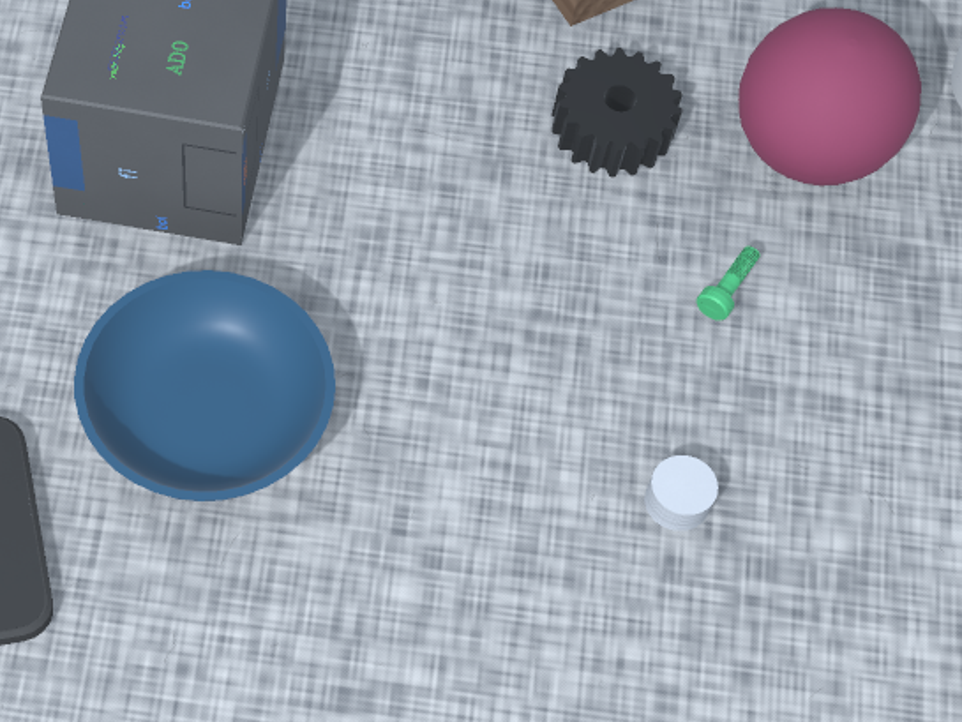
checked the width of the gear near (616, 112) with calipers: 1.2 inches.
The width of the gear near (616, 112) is 1.2 inches.
